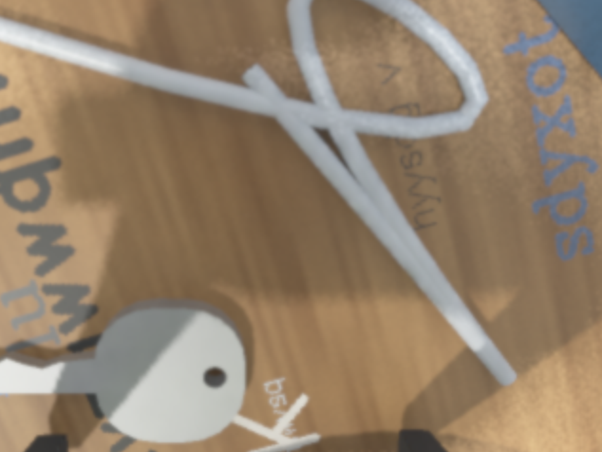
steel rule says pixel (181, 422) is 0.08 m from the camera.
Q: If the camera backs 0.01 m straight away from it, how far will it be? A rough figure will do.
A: Going by the figure you gave, it's 0.09 m.
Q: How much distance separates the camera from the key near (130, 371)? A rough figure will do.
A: The depth of the key near (130, 371) is 0.08 m.
